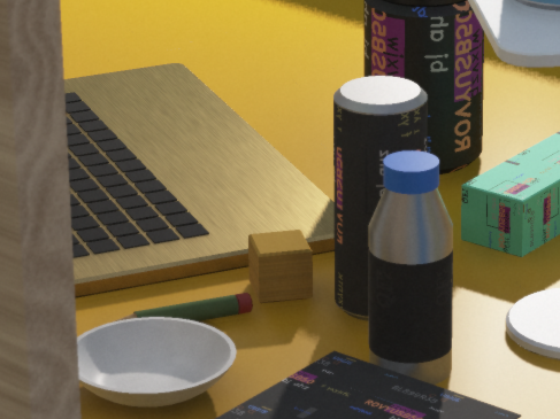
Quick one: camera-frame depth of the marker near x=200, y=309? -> Its depth is about 1.54m.
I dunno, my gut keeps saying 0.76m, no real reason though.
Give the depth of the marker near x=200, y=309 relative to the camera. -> I'd estimate 1.54m.
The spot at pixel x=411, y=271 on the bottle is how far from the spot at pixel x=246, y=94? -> approx 0.47m
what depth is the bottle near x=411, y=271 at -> Around 1.44m.
